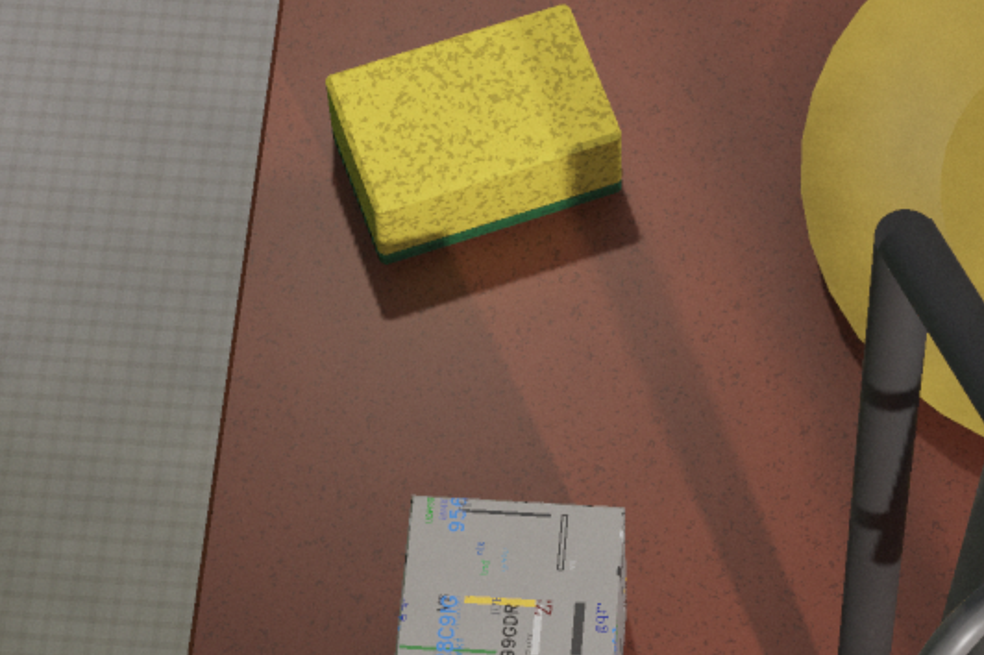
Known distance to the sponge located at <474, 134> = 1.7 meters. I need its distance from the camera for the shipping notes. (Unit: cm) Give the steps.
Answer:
Distance from the camera ≈ 170.0 cm (as stated)
Answer: 170.0 cm
